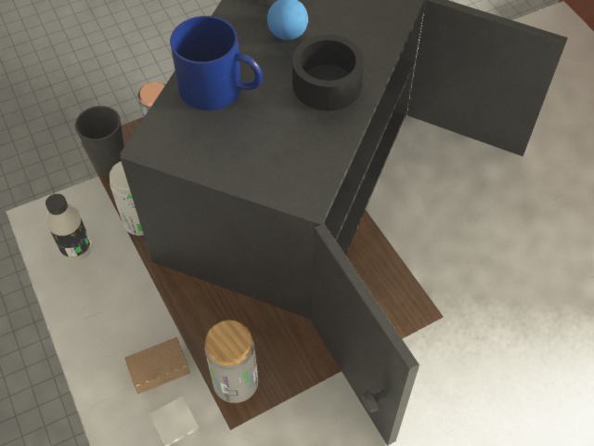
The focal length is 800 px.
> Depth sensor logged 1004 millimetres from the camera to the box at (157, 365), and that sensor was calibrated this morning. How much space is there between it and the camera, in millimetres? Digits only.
1004
